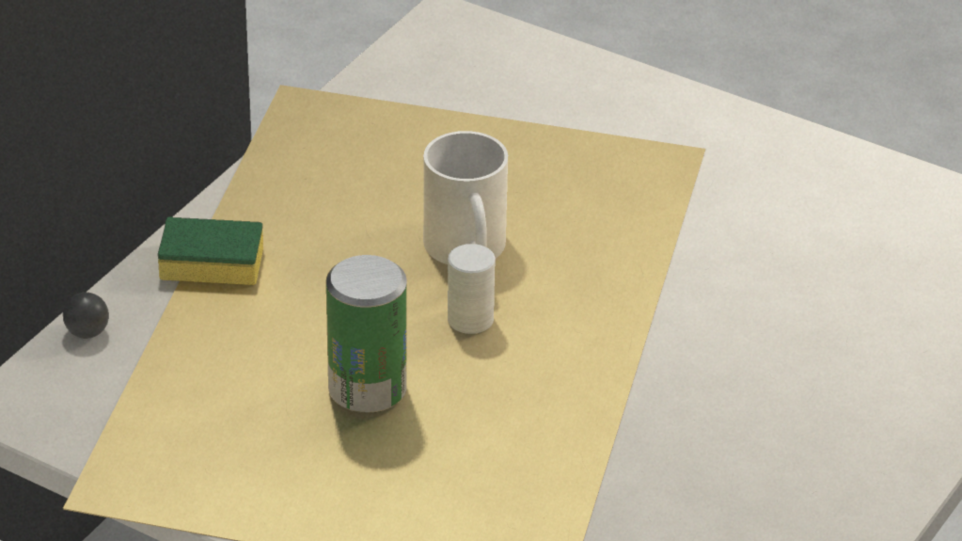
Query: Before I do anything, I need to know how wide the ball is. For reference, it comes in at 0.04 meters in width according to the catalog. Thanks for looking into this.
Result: 0.04 meters
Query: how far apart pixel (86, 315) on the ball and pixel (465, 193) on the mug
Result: 0.35 meters
